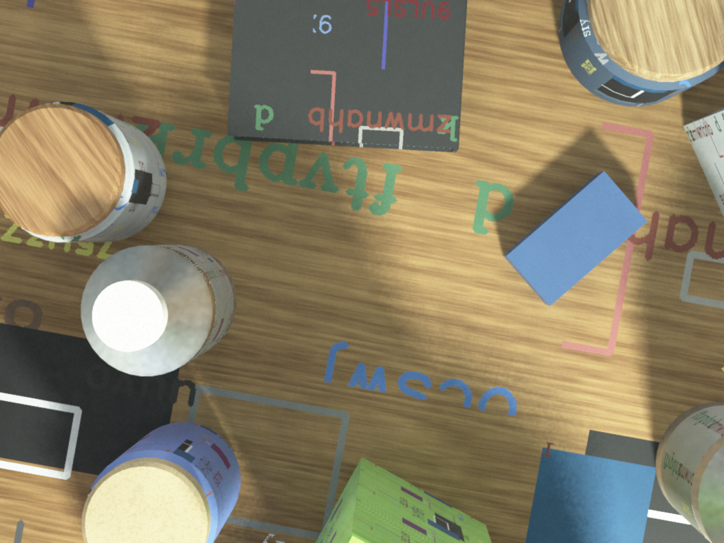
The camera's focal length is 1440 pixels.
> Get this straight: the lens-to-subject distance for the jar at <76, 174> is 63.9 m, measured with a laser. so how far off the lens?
Roughly 63.9 centimeters. The 63.9 m figure must have the wrong number or unit.
